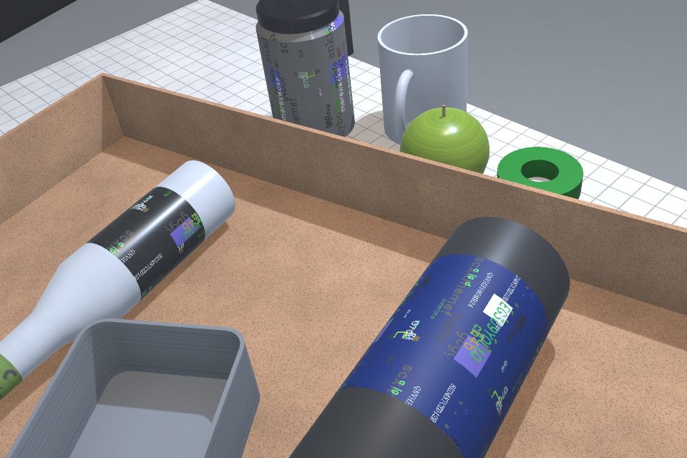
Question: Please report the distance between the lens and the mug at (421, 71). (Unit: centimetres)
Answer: 63.3 centimetres

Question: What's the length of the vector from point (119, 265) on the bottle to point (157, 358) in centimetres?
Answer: 7.8 centimetres

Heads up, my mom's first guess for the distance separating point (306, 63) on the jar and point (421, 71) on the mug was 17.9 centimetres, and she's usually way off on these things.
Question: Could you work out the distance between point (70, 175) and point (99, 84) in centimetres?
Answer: 9.5 centimetres

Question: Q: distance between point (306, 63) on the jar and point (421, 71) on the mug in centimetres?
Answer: 10.2 centimetres

